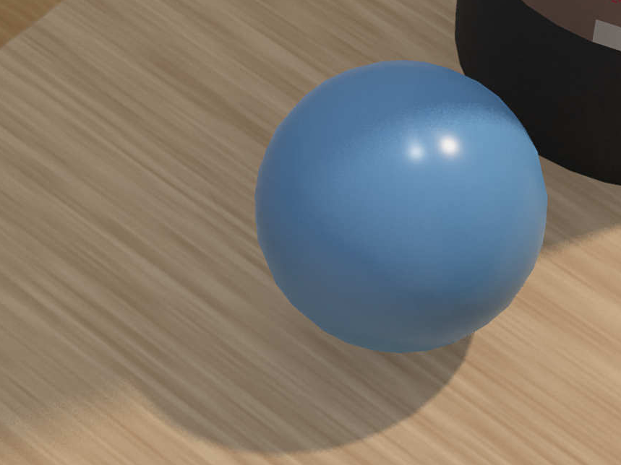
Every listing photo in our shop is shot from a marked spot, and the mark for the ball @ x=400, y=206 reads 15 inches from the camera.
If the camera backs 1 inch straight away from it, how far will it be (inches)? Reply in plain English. Going by the figure you gave, it's 16 inches.
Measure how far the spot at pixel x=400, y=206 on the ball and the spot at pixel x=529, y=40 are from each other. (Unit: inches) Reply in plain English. I get 2.6 inches.
